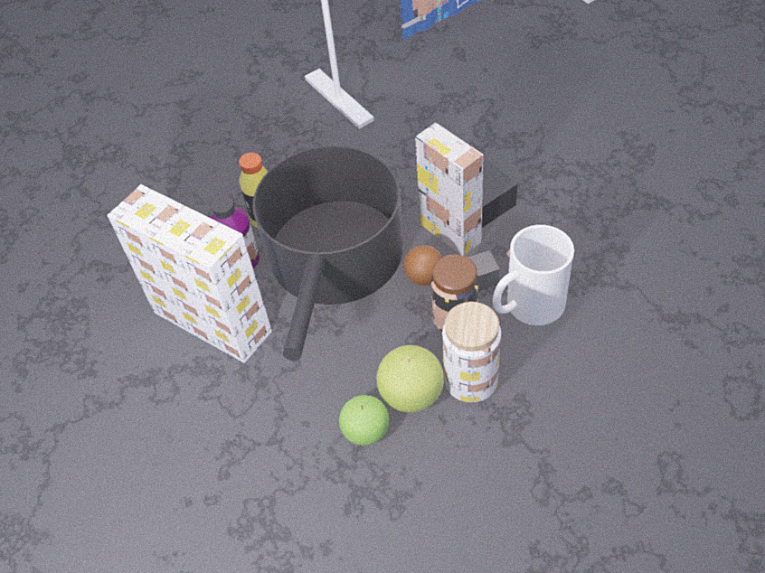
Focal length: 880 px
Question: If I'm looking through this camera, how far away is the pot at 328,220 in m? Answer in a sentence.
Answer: I'd estimate 1.317 metres.

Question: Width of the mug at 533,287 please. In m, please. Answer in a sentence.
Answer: I'd put it at 0.081 metres.

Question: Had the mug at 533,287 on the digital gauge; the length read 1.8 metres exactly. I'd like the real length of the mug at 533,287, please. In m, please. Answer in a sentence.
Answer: I think there's been a mix-up: it looks like 0.133 metres, not 1.8 metres.

